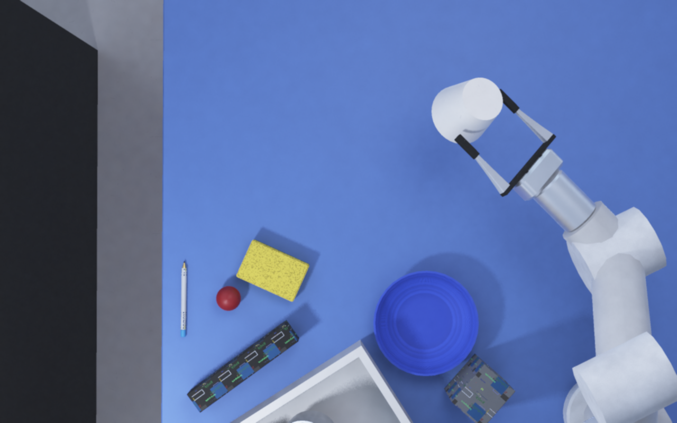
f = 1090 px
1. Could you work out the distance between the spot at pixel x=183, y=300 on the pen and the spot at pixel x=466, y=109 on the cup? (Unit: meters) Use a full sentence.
The segment joining the spot at pixel x=183, y=300 on the pen and the spot at pixel x=466, y=109 on the cup has a length of 0.58 m.
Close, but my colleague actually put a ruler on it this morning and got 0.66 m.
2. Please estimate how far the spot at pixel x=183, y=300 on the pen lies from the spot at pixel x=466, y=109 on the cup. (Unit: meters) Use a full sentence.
The 3D distance between the spot at pixel x=183, y=300 on the pen and the spot at pixel x=466, y=109 on the cup comes to 0.66 m.
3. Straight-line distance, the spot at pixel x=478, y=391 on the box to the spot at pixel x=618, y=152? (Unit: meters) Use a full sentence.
Between the spot at pixel x=478, y=391 on the box and the spot at pixel x=618, y=152, the distance is 0.52 m.
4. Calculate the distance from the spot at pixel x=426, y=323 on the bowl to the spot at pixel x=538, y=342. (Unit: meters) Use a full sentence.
The vector from the spot at pixel x=426, y=323 on the bowl to the spot at pixel x=538, y=342 has a length of 0.21 m.
